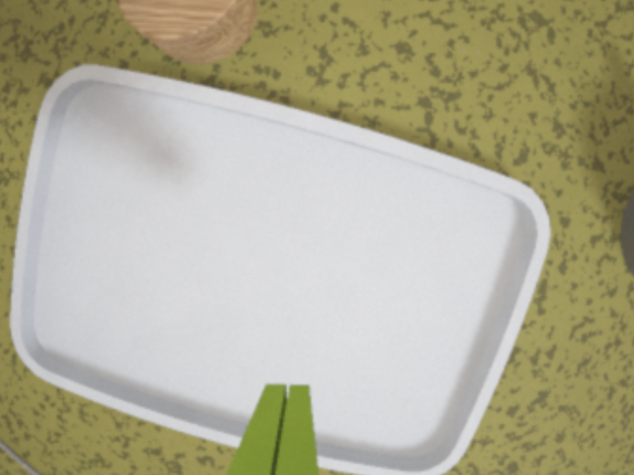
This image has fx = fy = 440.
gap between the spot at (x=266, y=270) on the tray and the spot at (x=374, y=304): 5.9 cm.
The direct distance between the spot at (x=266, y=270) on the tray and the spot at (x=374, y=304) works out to 5.9 cm.
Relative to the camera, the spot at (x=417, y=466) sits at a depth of 23.3 cm.
